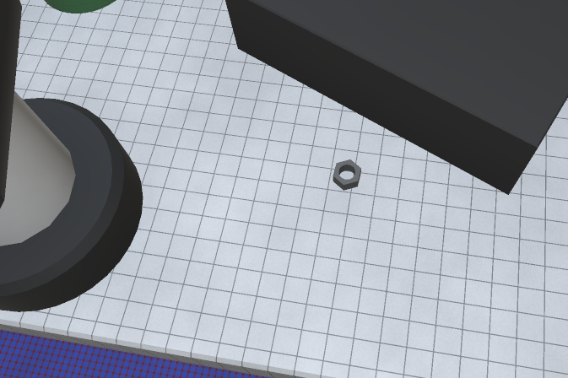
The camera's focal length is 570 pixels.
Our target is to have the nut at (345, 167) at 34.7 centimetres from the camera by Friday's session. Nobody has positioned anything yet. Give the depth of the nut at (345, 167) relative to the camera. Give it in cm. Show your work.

Real size: about 1.3 cm
Endpoints: (334, 171), (359, 178)
Size in pixels = sqrt((359 - 334)^2 + (178 - 171)^2) = 26 px
Depth = focal length * real size / size in pixels = 570 * 1.3 / 26 = 28.5 cm
